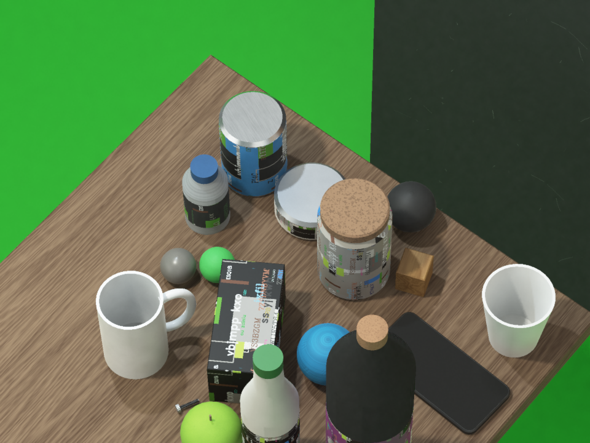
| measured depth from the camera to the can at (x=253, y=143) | 2.8 meters |
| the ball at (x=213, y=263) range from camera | 2.8 meters |
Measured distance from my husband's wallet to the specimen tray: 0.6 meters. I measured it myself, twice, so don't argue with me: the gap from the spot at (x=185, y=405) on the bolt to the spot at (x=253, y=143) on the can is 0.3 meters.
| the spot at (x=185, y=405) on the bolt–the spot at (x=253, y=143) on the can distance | 0.3 meters |
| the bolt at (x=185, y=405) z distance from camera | 2.8 meters |
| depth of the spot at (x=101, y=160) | 3.8 meters |
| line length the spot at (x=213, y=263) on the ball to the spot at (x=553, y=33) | 0.6 meters |
